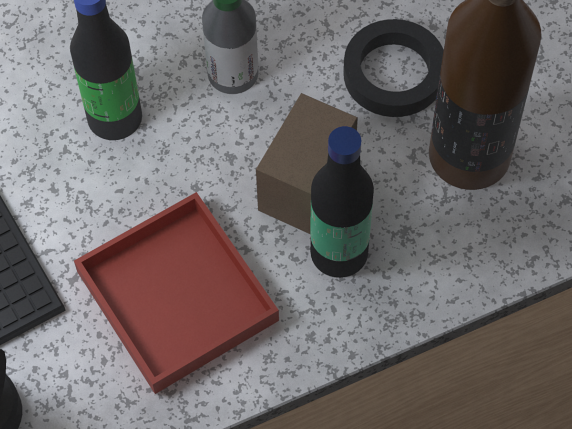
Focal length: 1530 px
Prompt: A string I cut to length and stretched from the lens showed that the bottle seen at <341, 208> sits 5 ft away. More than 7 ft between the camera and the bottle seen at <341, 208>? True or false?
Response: false

